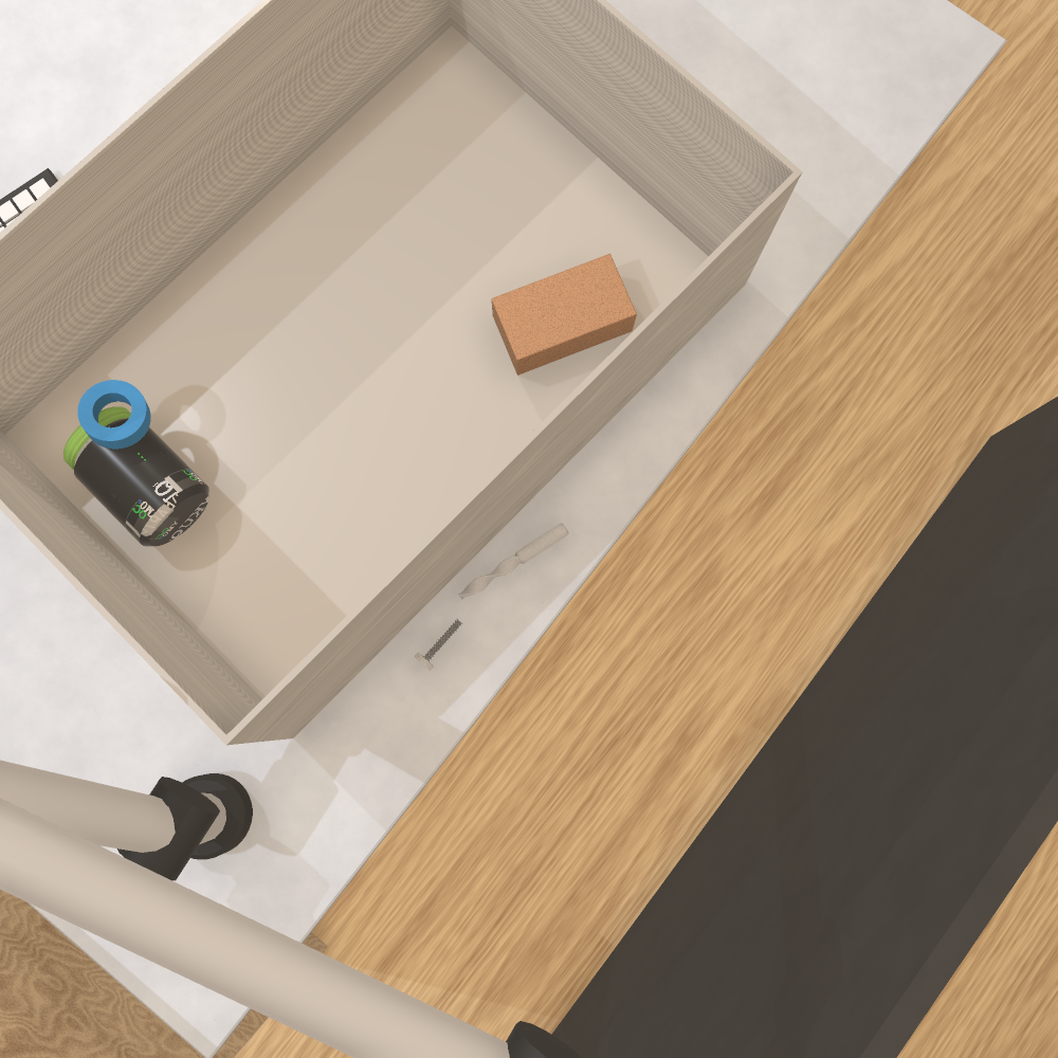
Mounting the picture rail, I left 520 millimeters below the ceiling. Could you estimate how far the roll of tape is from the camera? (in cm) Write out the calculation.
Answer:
Real size ≈ 5.5 cm
Edges: (87, 432), (142, 395)
Size in the image = sqrt((142 - 87)^2 + (432 - 395)^2) = 66 px
Focal length ≈ 1080 px
Distance from the camera = focal length * real size / size in the image = 1080 * 5.5 / 66 = 90.0 cm
